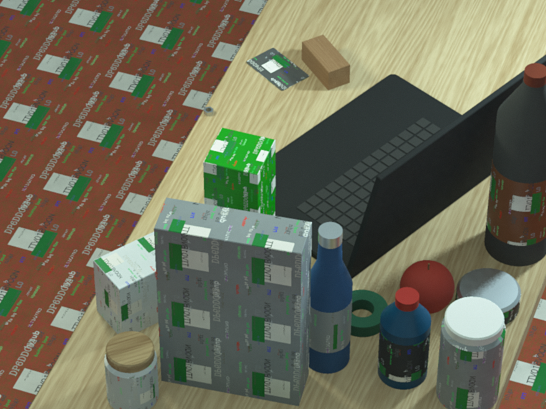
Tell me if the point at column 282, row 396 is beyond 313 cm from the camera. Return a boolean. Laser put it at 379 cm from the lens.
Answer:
True
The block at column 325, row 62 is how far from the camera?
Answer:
The range from the camera to the block at column 325, row 62 is 439 cm.
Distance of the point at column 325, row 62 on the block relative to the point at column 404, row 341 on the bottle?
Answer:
Between the point at column 404, row 341 on the bottle and the point at column 325, row 62 on the block, the distance is 84 cm.
